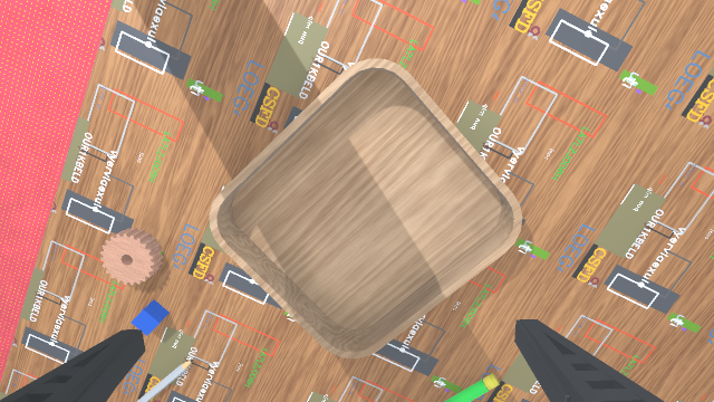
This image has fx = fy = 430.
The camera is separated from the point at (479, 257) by 368 mm.
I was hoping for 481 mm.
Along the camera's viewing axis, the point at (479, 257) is 368 mm out.
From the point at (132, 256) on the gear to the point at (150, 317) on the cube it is 64 mm.
